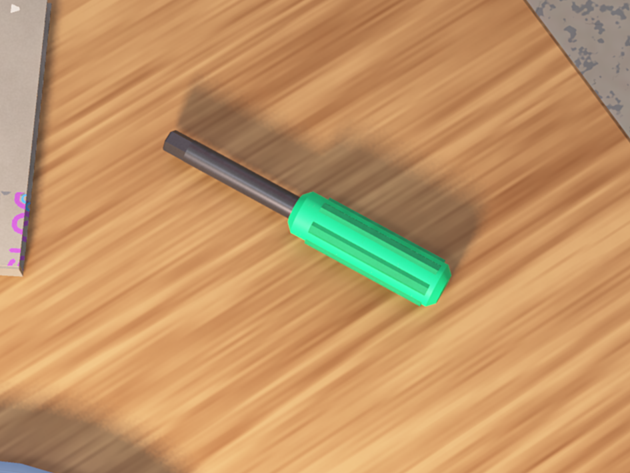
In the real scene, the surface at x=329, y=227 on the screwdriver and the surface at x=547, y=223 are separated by 9.2 cm, point to point.
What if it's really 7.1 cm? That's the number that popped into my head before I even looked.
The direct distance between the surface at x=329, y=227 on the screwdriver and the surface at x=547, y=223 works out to 9.2 cm.
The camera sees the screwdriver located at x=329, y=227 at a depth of 69.5 cm.
